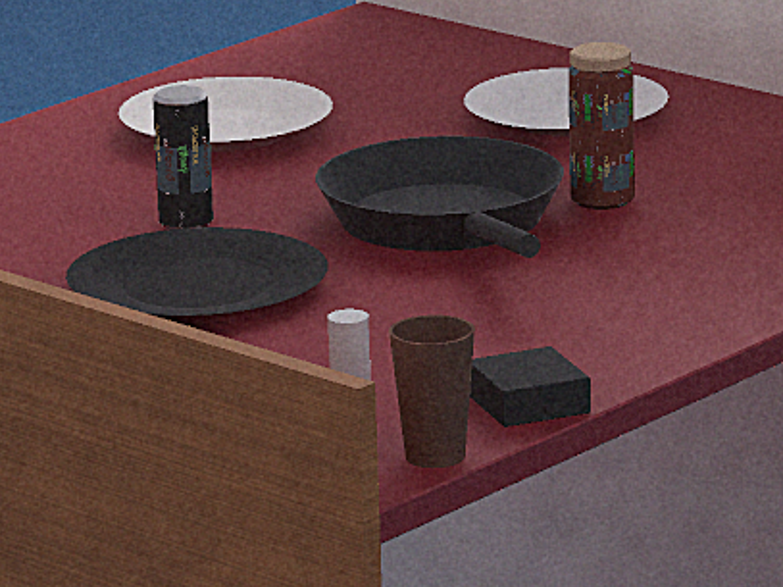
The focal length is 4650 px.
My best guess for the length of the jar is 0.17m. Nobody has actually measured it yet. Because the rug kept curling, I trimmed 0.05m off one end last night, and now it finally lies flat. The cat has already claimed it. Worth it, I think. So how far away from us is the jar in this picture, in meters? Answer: About 4.47m
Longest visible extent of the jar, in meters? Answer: About 0.16m
